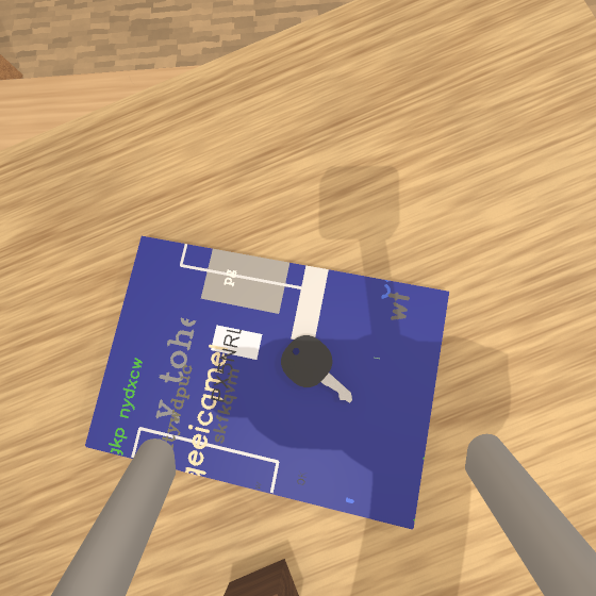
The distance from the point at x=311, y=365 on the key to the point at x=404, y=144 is 15 centimeters.
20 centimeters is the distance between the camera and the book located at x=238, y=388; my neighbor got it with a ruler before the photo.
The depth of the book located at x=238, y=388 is 20 centimeters.
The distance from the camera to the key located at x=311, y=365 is 19.6 centimeters.
